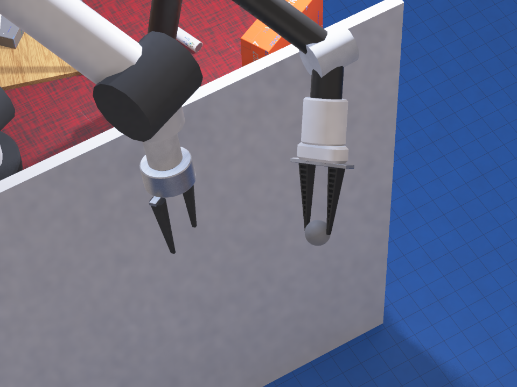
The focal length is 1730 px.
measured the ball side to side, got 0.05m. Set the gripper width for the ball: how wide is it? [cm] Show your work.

Actual size ≈ 5.0 cm, as given
So the width is 5.0 cm.
